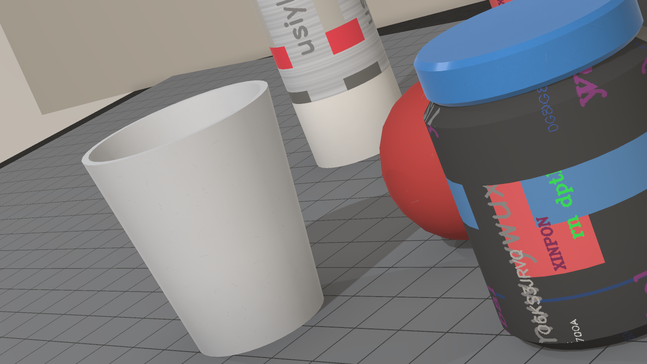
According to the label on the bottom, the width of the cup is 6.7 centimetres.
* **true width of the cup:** 6.7 centimetres
